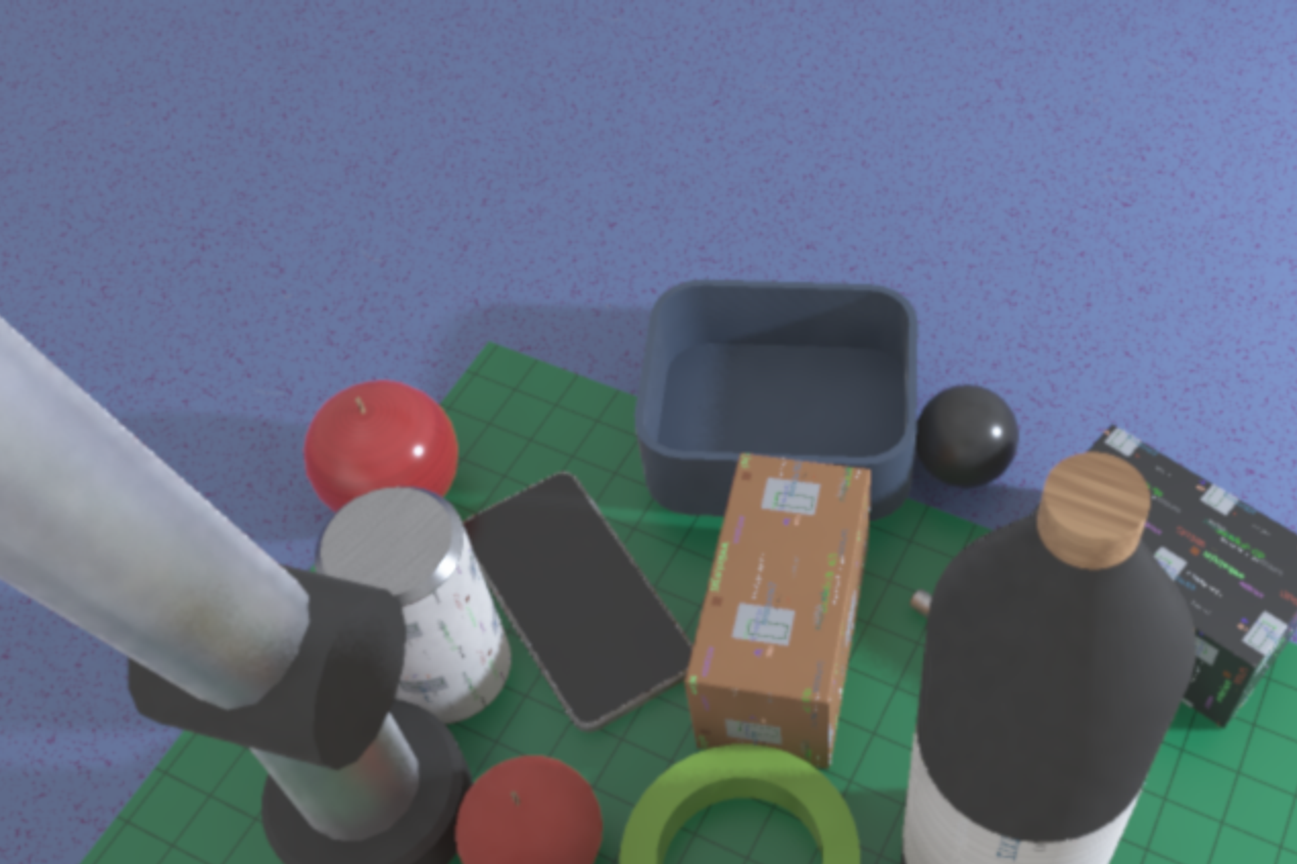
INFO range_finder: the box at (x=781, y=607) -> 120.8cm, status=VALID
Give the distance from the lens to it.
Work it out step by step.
Distance = 120.8 cm (as stated)
Answer: 120.8 cm
